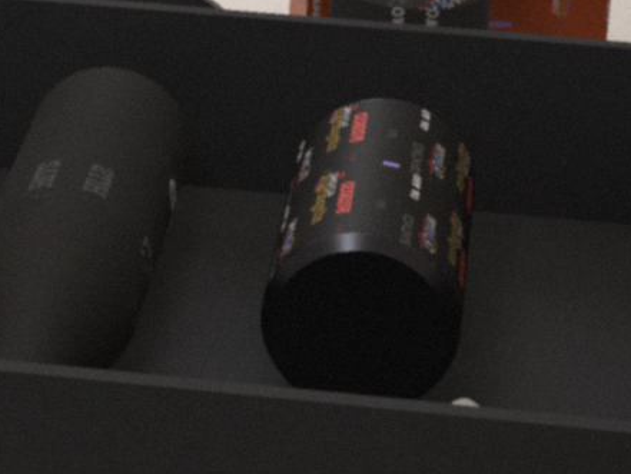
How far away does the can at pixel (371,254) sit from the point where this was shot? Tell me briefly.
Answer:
The depth of the can at pixel (371,254) is 96.1 cm.
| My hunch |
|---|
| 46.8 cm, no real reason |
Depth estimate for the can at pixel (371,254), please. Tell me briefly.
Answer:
In camera coordinates, the can at pixel (371,254) has a depth of 96.1 cm.
